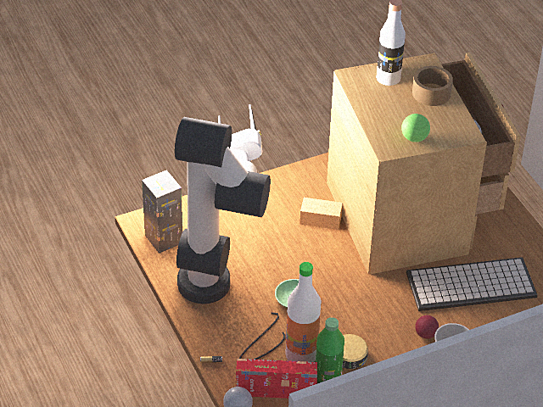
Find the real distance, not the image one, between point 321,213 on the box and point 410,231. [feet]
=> 0.9 ft
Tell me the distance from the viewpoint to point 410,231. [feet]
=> 12.2 ft
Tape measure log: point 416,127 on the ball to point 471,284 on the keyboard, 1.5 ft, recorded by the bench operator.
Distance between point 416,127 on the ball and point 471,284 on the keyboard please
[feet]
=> 1.5 ft
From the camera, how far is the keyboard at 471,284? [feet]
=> 12.1 ft
